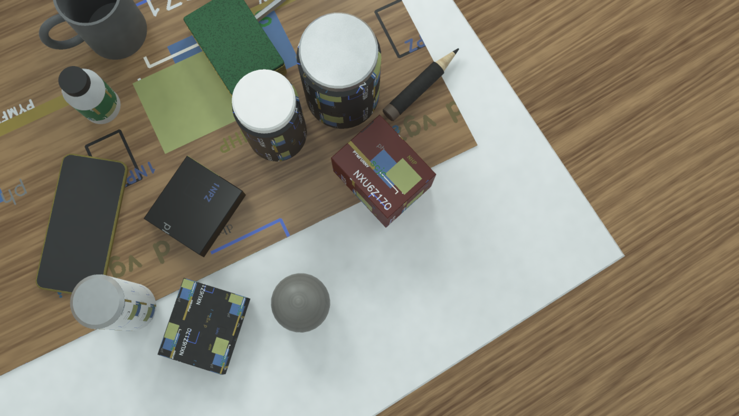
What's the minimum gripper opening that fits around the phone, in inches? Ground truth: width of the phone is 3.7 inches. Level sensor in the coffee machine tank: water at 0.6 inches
The stated value is 3.7 inches.

